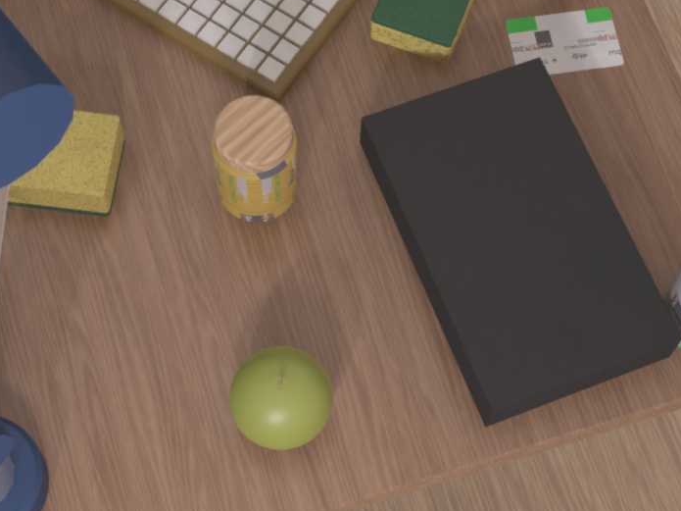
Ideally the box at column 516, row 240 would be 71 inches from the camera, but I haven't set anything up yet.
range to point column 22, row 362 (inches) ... 41
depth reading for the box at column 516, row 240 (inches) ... 41
